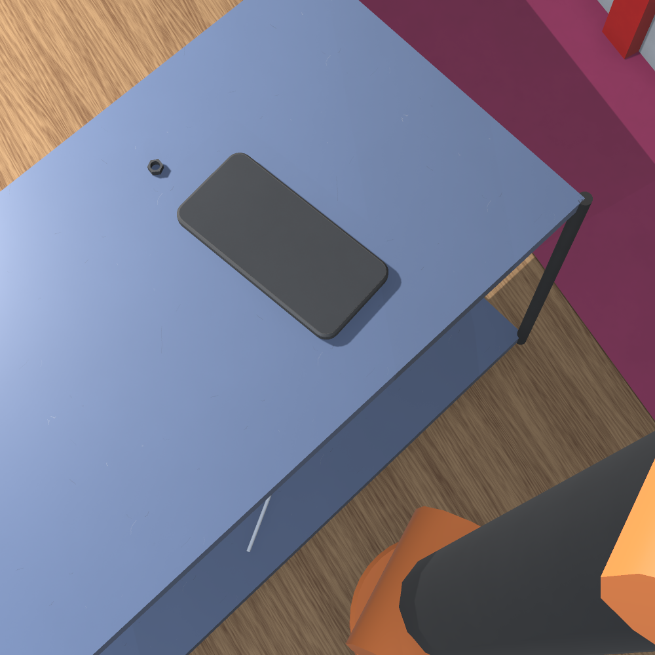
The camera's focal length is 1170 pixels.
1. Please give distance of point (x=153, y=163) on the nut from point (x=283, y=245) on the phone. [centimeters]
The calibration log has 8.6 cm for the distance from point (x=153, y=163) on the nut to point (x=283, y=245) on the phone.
No need to estimate: it's 8.6 cm.
